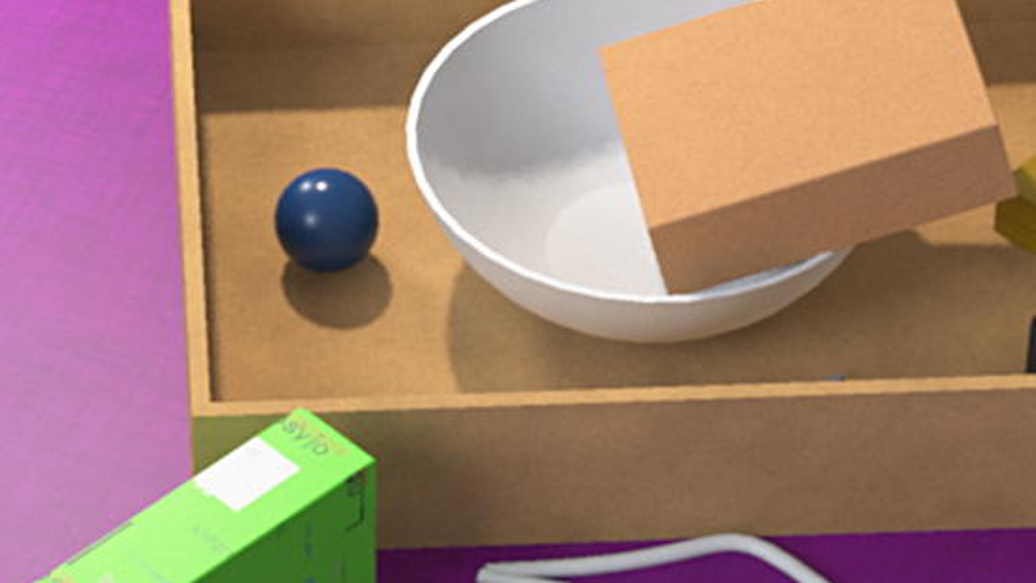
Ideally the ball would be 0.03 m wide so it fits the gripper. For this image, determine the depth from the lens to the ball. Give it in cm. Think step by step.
Actual size ≈ 4.2 cm
Edge pixels: (274, 220), (378, 220)
Size in the image = 378 - 274 = 104 px
Focal length ≈ 6400 px
Depth = focal length × actual size / size in the image = 6400 × 4.2 / 104 = 258.5 cm
